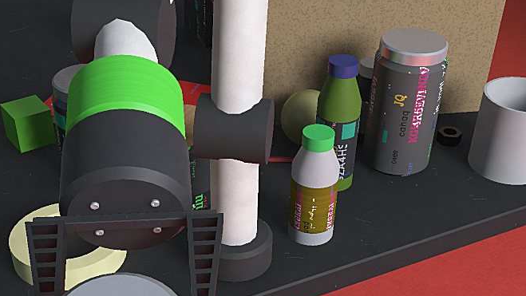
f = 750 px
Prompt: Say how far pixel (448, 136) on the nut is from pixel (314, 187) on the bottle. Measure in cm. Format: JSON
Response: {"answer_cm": 27.3}

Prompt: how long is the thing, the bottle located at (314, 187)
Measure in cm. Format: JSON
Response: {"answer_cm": 12.2}

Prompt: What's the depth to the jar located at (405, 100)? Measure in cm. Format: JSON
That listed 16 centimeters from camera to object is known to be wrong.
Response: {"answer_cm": 79.2}

